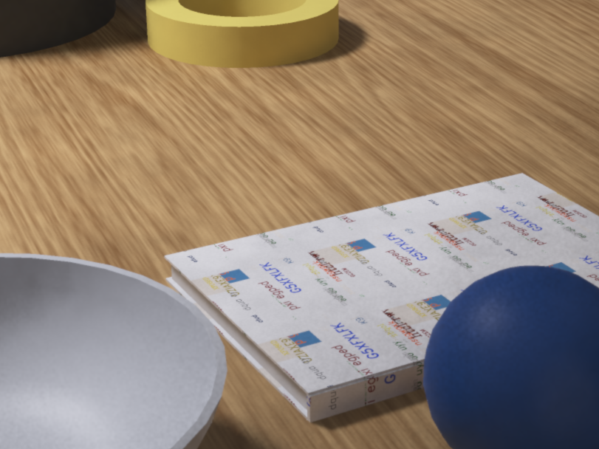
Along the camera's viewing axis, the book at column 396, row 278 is 54 cm out.
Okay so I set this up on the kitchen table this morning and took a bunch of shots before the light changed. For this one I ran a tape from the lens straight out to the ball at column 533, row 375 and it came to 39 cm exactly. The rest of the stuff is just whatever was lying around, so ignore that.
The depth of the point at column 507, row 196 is 60 cm.
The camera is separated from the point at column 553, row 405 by 39 cm.
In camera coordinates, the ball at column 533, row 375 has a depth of 39 cm.
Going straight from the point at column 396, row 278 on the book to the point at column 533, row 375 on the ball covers 15 cm.
